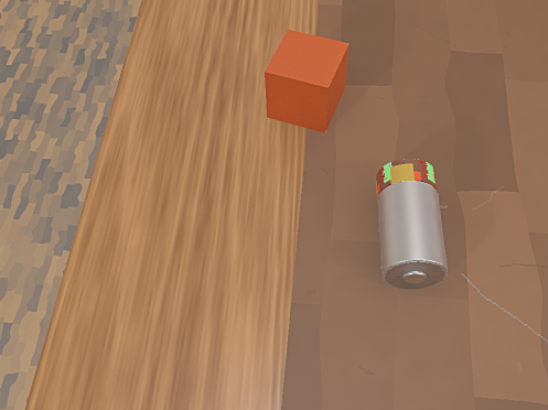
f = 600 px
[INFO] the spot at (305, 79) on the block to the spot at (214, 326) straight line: 12 cm
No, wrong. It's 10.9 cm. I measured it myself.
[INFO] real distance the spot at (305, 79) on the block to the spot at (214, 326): 10.9 cm
